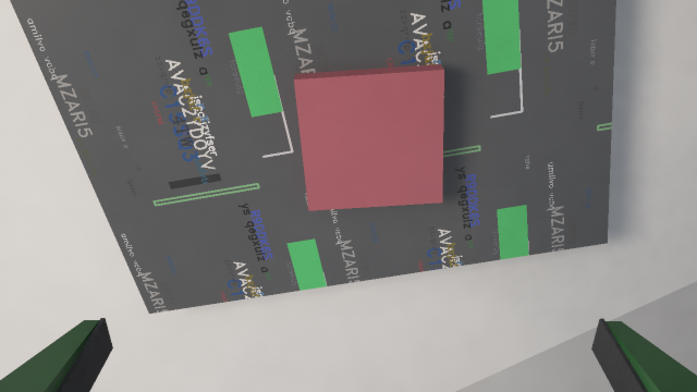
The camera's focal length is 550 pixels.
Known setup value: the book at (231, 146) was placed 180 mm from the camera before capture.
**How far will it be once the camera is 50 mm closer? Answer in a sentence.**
Going by the figure you gave, it's 130 mm.

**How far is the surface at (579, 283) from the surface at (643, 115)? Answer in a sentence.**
I get 70 mm.

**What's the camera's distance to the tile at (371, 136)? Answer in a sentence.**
That's 172 mm.

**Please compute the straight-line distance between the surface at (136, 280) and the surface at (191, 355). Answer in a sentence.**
I get 48 mm.

